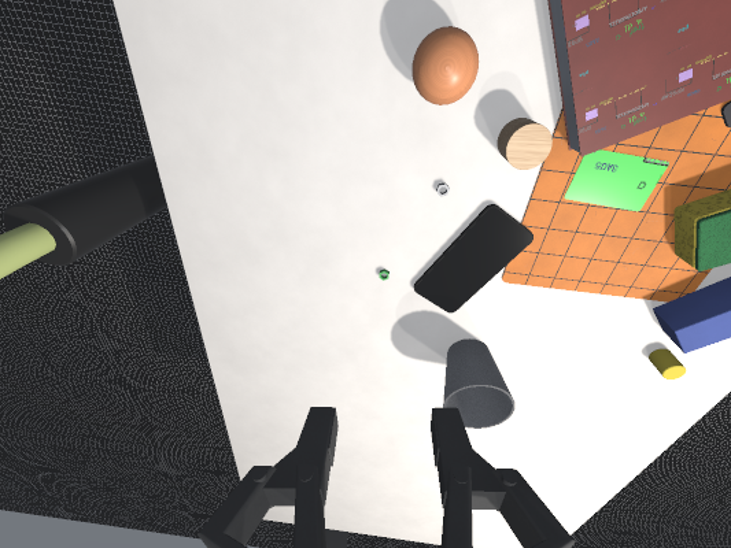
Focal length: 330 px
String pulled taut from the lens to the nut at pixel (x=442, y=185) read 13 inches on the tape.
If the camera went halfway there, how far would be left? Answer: Going by the figure you gave, it's 6.5 inches.
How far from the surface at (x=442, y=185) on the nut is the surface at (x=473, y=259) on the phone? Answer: The distance from the surface at (x=473, y=259) on the phone to the surface at (x=442, y=185) on the nut is 3.6 inches.
